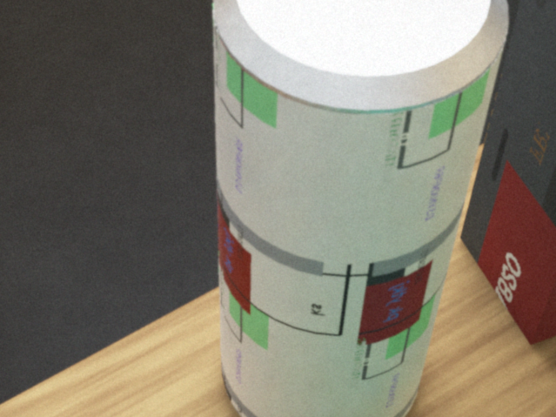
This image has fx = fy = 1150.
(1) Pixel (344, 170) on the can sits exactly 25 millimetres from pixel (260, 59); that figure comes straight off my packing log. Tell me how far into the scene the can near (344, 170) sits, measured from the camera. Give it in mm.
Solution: 206 millimetres
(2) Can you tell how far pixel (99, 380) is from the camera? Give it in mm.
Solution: 308 millimetres
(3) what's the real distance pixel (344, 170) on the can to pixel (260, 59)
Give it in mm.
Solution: 25 millimetres
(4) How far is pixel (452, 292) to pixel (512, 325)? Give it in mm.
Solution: 19 millimetres
